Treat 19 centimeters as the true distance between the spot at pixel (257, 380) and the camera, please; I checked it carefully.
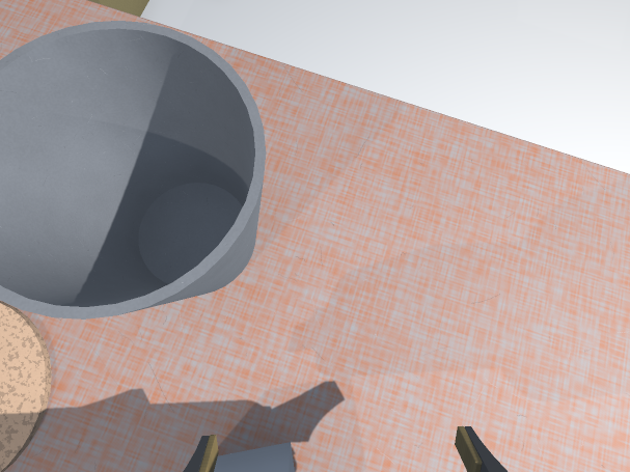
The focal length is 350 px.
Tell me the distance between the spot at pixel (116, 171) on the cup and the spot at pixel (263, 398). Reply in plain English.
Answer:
It comes to 14 centimeters.
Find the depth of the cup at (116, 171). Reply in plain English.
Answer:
That's 17 centimeters.
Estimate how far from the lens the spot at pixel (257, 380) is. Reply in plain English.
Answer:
19 centimeters from the camera.
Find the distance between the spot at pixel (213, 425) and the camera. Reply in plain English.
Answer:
Depth: 18 centimeters.
